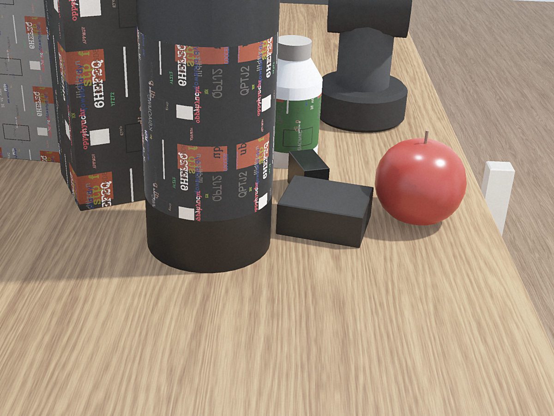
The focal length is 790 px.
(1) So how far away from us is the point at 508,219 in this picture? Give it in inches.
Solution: 99.2
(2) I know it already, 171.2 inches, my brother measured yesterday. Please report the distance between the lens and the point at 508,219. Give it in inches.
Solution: 171.2
